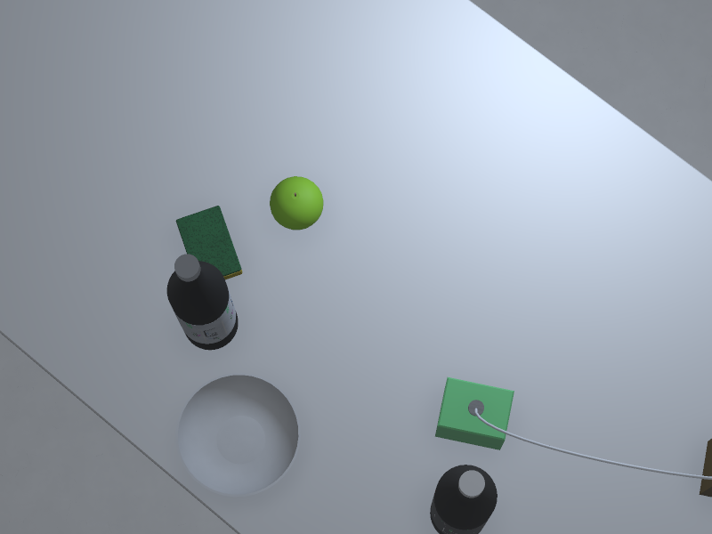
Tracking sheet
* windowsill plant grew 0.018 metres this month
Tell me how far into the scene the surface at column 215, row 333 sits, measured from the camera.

2.14 metres

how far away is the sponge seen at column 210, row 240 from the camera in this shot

2.24 metres

